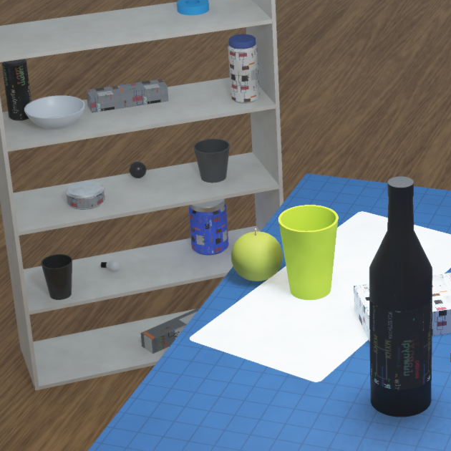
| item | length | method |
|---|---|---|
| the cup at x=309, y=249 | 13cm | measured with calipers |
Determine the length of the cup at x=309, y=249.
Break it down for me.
Actual span = 13.0 cm (your figure)
So the length is 13.0 cm.
